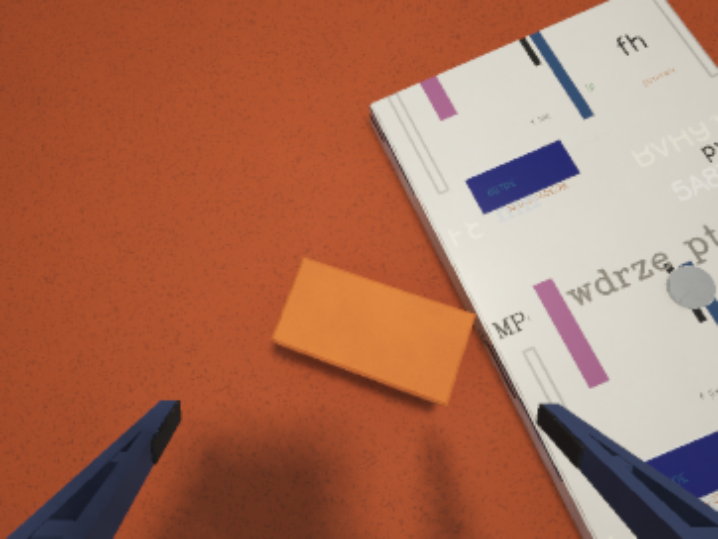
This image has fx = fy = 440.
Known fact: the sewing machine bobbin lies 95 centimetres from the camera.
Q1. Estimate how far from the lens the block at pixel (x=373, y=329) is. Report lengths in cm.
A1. 19.5 centimetres

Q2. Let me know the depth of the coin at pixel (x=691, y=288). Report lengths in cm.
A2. 21.4 centimetres

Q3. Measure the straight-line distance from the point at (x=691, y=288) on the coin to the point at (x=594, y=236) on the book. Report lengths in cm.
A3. 4.6 centimetres

